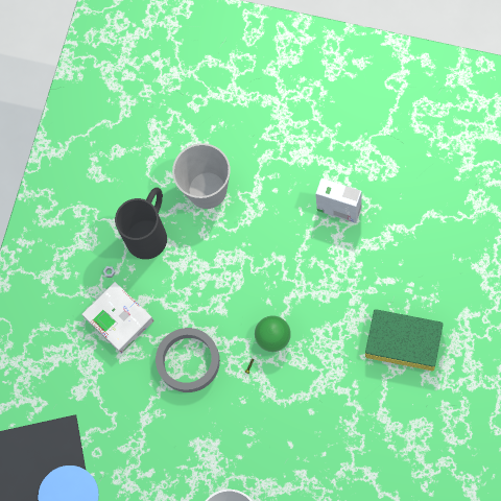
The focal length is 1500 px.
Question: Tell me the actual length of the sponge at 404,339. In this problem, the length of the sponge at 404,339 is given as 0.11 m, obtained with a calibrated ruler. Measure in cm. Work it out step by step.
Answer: Physical size = 11.0 cm (as stated)
There's nothing to calculate: the length is 11.0 cm.
